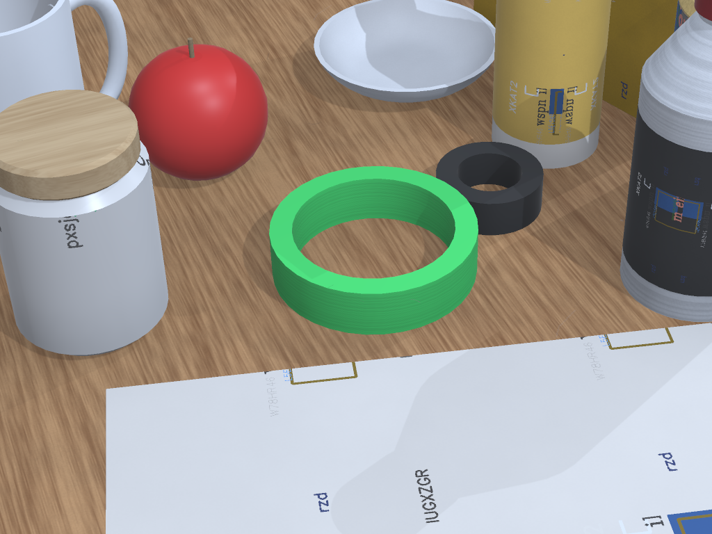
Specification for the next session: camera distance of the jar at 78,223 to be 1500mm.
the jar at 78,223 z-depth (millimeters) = 605
